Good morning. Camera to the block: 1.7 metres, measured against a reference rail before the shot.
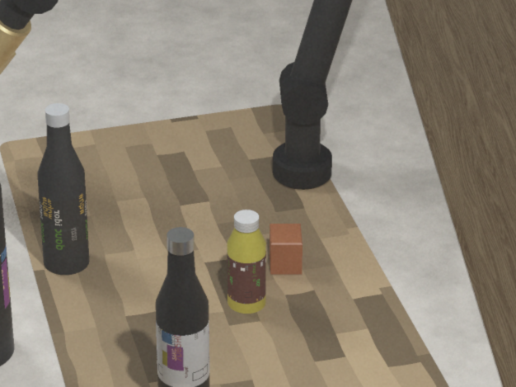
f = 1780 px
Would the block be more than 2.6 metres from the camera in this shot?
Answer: No
